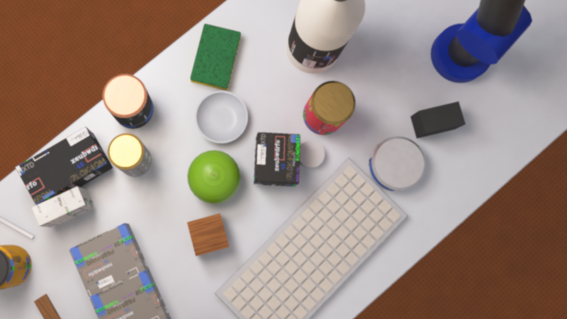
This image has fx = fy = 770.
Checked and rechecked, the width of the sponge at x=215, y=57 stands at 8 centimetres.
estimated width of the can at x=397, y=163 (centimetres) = 11
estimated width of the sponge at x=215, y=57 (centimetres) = 8
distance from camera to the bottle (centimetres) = 131
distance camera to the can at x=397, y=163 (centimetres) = 154
